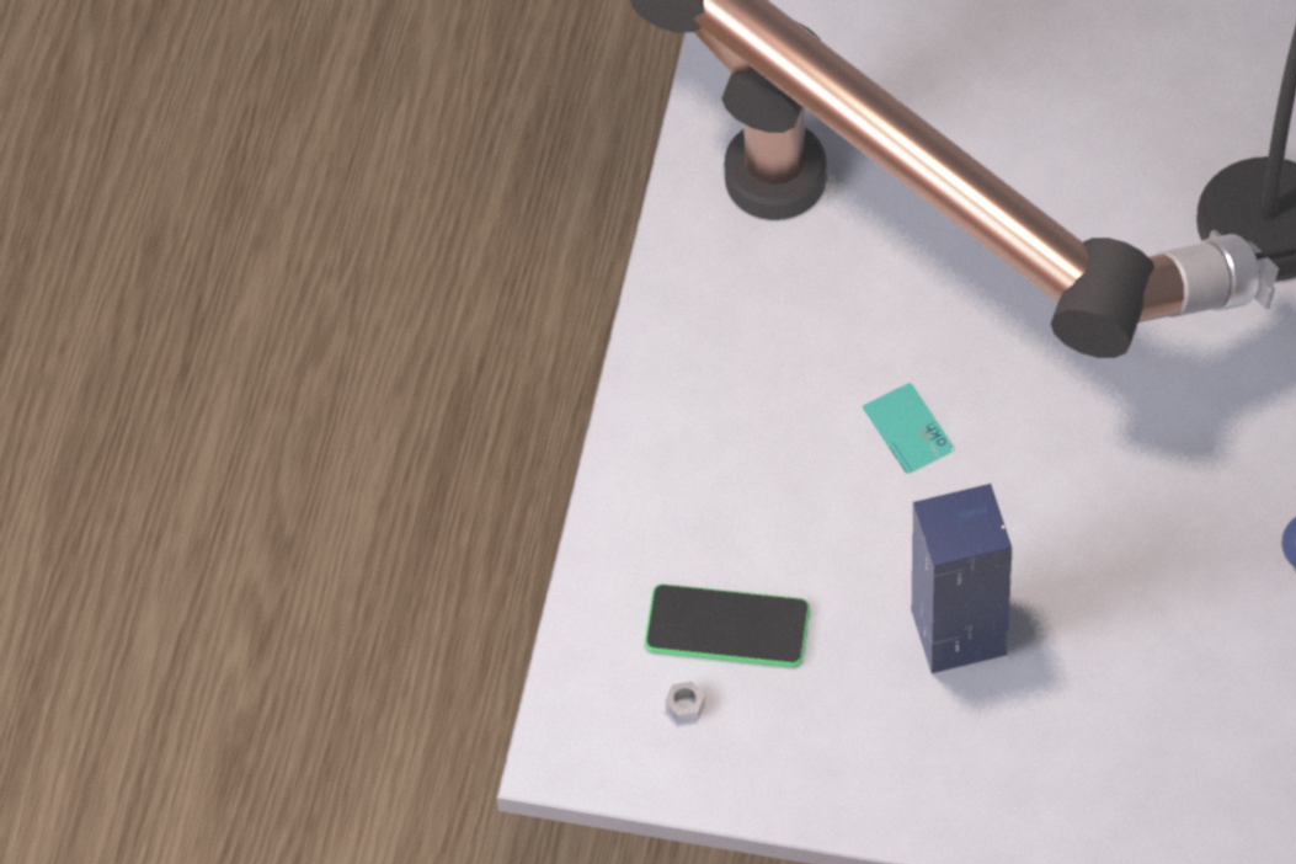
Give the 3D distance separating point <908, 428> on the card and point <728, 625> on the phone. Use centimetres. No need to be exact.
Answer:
A string stretched from point <908, 428> on the card to point <728, 625> on the phone would measure 27 cm.
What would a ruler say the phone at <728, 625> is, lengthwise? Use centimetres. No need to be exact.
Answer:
Along its longest axis, the phone at <728, 625> measures 15 cm.
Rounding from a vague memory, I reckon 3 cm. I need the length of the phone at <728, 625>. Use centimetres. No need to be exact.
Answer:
The overall length of the phone at <728, 625> works out to 15 cm.
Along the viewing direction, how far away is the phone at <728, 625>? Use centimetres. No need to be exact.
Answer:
The phone at <728, 625> sits 514 cm from the camera.
